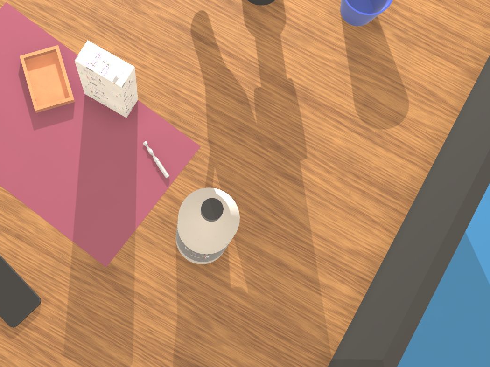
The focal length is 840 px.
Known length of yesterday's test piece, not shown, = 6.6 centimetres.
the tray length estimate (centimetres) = 10.9
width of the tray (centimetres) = 7.1
